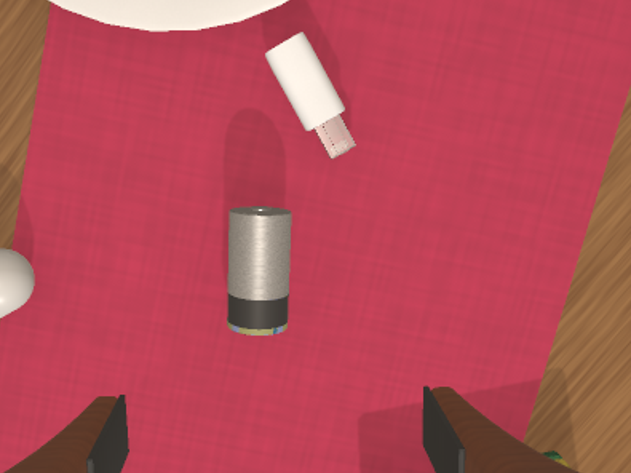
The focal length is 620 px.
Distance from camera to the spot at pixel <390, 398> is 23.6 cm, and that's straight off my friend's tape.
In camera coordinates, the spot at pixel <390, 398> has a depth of 23.6 cm.
